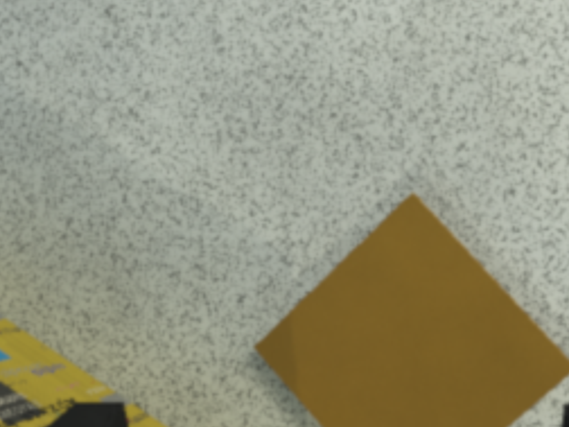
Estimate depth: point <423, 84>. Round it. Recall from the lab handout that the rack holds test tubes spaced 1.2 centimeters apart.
About 24 centimeters from the camera.
